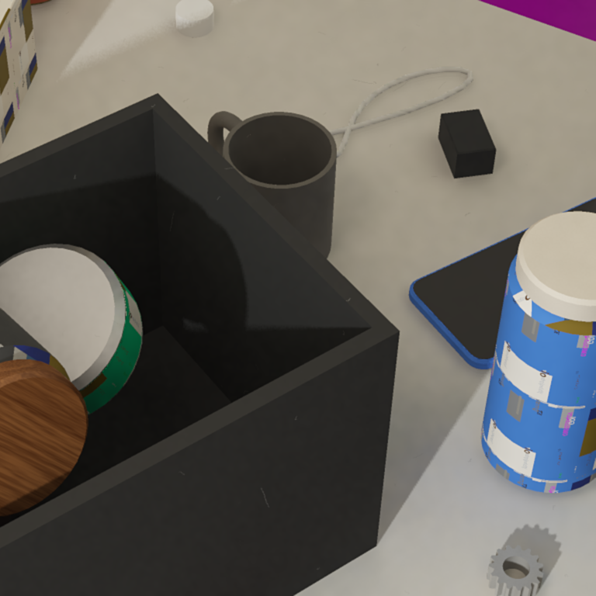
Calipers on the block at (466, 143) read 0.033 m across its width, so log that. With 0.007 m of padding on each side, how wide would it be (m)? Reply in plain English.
That comes to 0.047 m.
